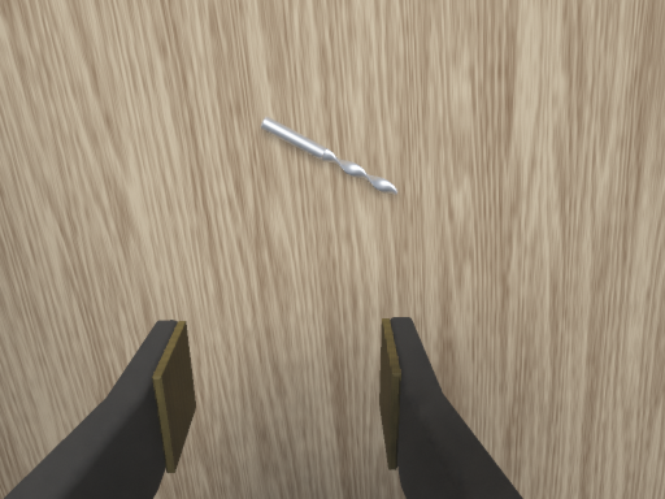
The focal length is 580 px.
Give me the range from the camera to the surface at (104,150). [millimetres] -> 244 millimetres
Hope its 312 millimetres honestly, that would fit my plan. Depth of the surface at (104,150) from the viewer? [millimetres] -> 244 millimetres
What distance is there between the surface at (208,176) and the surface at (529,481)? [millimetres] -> 223 millimetres
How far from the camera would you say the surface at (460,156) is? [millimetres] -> 243 millimetres
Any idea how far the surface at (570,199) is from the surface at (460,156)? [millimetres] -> 52 millimetres
